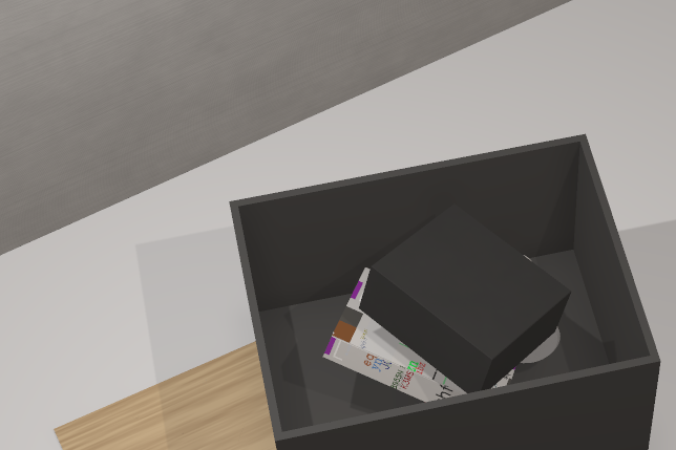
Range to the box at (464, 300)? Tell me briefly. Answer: 2.01 m, roughly.
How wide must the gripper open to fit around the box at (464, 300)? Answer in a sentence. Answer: I'd put it at 0.18 m.
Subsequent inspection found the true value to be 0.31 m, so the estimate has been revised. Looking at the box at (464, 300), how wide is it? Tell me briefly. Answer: 0.31 m, going by the figure you gave.
